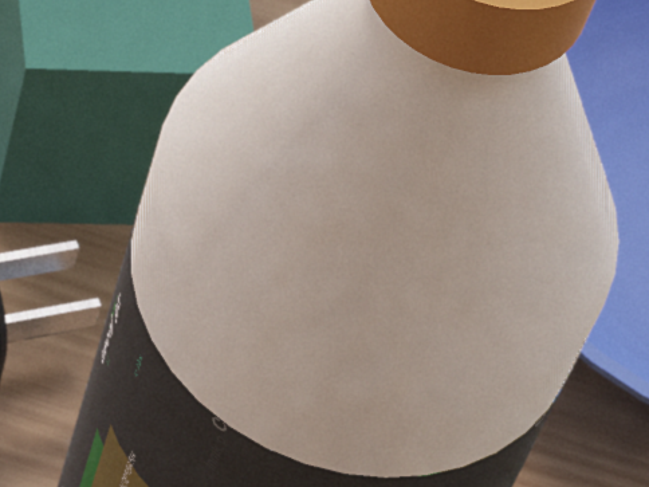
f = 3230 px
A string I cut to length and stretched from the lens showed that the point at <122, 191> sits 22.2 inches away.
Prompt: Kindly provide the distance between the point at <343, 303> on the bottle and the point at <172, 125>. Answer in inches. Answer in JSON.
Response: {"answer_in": 1.5}

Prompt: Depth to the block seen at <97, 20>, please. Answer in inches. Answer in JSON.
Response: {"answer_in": 21.3}

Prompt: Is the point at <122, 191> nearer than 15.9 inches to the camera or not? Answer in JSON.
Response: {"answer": false}

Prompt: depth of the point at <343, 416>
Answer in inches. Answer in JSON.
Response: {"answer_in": 16.1}

